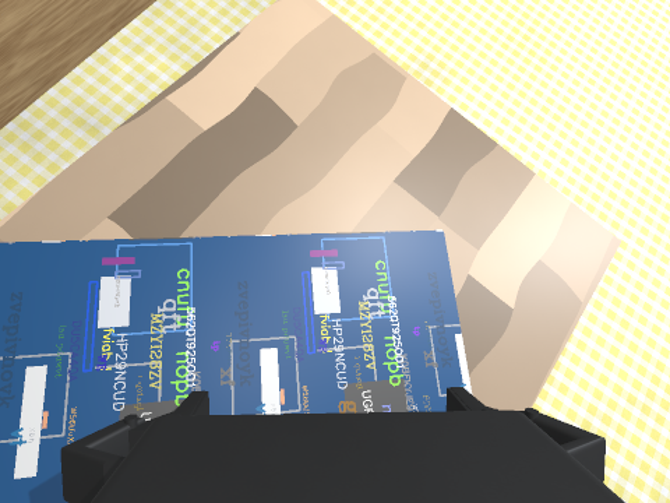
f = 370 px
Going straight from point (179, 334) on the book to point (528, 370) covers 204 mm.
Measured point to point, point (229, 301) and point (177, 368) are 40 mm apart.
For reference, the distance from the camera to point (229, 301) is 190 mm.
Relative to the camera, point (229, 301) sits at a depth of 190 mm.
